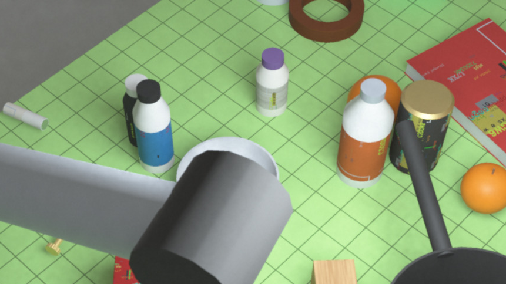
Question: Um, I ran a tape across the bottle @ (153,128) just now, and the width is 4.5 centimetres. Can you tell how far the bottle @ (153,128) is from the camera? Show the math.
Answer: Real size: about 4.5 cm (given)
Edge pixels: (134, 128), (170, 124)
Size in pixels = sqrt((170 - 134)^2 + (128 - 124)^2) = 36 px
Focal length: about 900 px
Distance = focal length * real size / size in pixels = 900 * 4.5 / 36 = 112.5 cm
